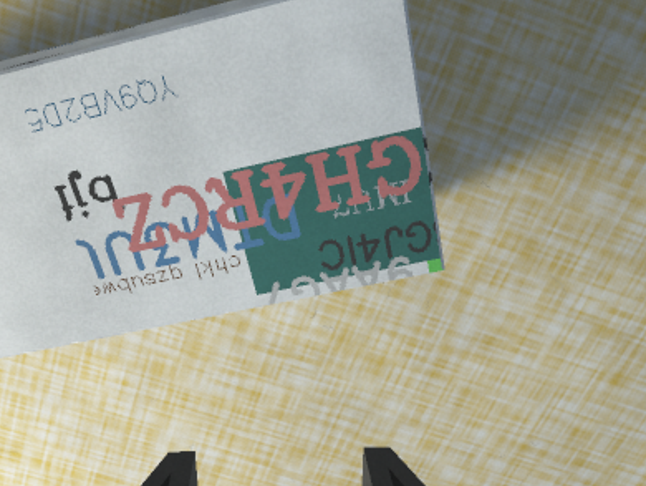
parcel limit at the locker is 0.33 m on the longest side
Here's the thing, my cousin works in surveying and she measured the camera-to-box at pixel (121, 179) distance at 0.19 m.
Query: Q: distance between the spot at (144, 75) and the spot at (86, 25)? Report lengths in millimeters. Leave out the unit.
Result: 68
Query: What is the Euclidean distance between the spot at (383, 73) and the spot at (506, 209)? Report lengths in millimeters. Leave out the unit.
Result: 99
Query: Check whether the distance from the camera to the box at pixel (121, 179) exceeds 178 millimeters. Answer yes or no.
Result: Yes.
